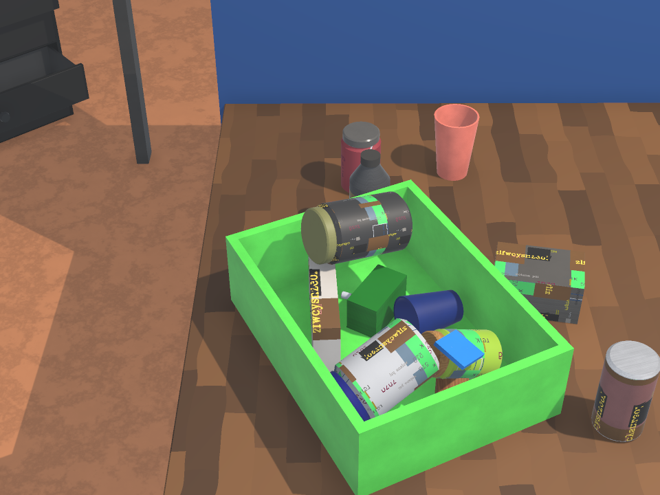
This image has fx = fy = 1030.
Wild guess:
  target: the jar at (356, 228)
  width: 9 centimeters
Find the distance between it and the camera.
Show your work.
True span ≈ 8.4 cm
Endpoints: (350, 198), (362, 258)
Span in the image = √((362 - 350)² + (258 - 198)²) = 61 px
Distance = focal length × true span / span in the image = 1030 × 8.4 / 61 = 141.8 cm
